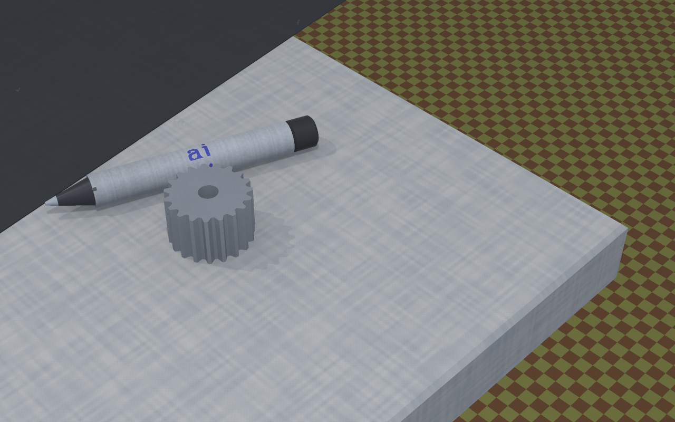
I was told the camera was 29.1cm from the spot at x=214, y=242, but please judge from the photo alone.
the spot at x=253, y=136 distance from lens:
42.6cm
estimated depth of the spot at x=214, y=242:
39cm
